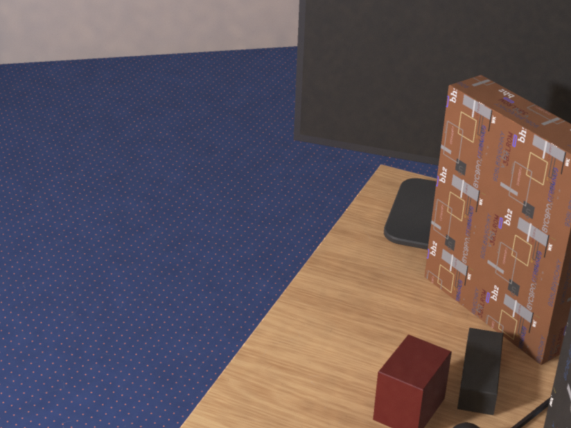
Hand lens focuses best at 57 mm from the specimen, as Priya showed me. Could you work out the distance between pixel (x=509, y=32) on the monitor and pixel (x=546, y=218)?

Straight line: 286 mm.

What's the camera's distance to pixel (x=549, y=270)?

Its depth is about 1206 mm.

